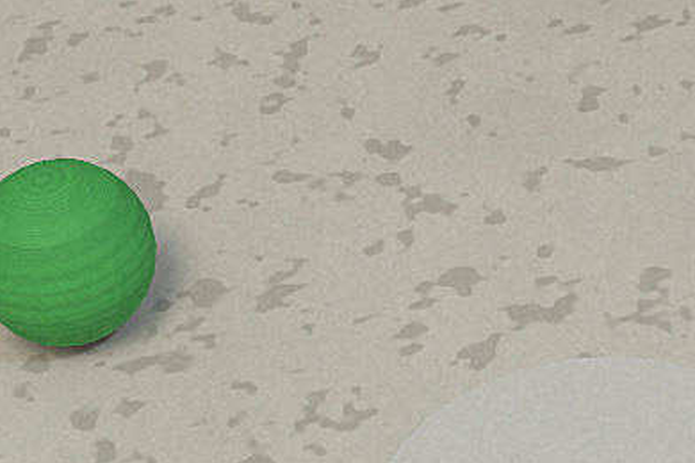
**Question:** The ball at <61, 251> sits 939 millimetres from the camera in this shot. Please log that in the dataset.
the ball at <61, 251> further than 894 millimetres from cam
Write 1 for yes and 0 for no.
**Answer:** 1

